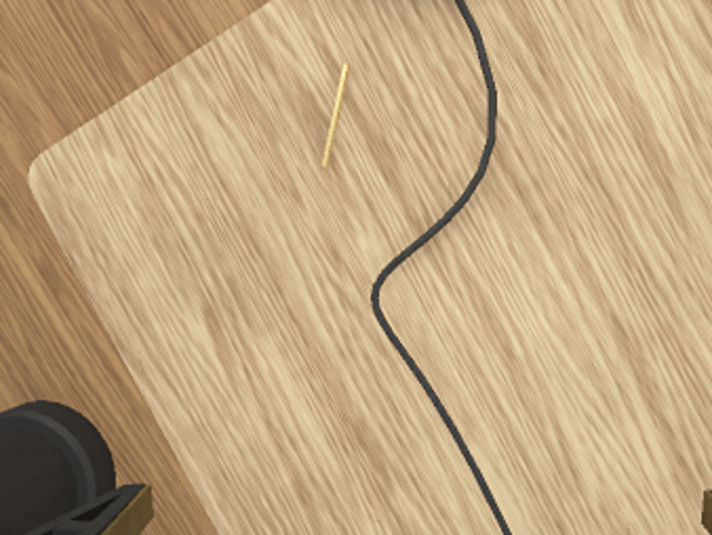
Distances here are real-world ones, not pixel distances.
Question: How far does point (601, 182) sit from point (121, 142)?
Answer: Approximately 10.4 inches

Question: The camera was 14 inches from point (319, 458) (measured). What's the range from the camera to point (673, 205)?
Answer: Approximately 11.7 inches

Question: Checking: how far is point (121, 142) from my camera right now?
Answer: Approximately 14.6 inches

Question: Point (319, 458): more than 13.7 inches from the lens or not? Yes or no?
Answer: Yes

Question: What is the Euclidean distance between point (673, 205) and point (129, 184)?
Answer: Approximately 12 inches

